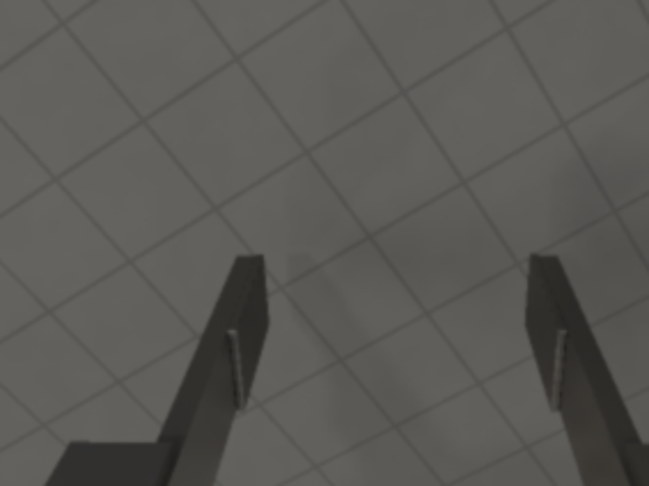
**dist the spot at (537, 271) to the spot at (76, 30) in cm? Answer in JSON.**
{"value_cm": 10.9}

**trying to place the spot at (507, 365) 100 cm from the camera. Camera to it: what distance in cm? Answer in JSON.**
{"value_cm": 17.8}

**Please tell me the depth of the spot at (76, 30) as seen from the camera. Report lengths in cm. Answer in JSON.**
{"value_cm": 14.1}

